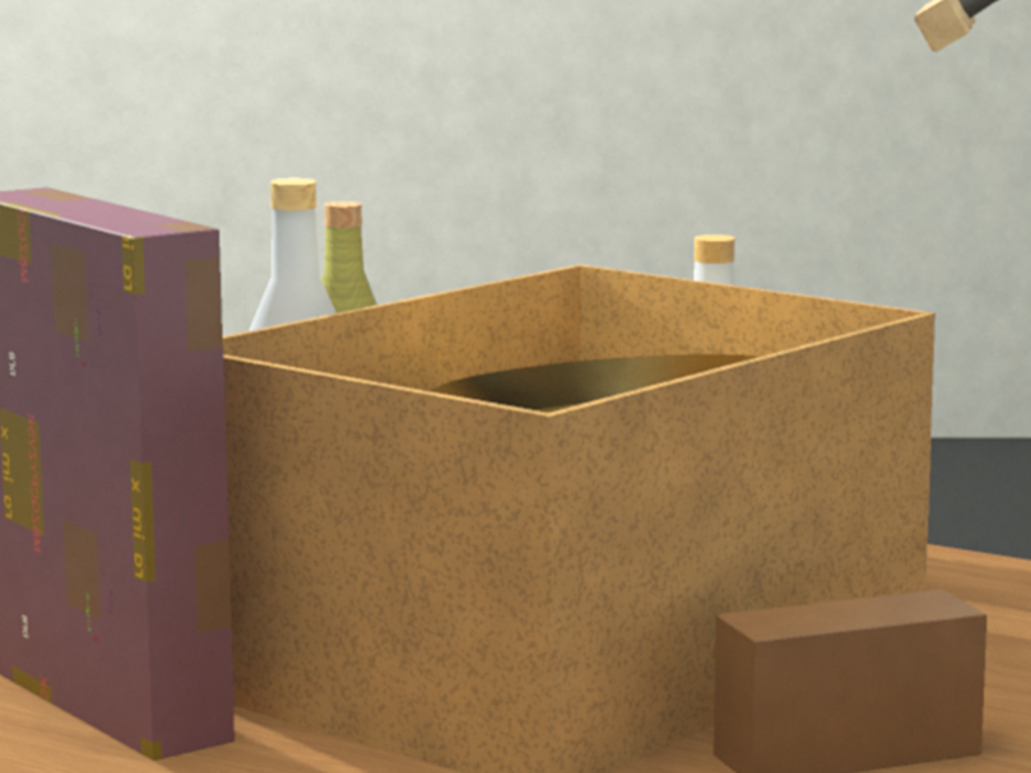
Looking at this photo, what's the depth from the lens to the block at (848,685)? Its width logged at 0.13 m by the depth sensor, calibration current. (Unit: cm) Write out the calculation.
Physical size ≈ 13.0 cm, as given
Opposite edges: (841, 600), (860, 770)
Size in pixels = √((860 - 841)² + (770 - 600)²) = 171 px
Focal length ≈ 2670 px
Distance = focal length · physical size / size in pixels = 2670 · 13.0 / 171 = 203.0 cm
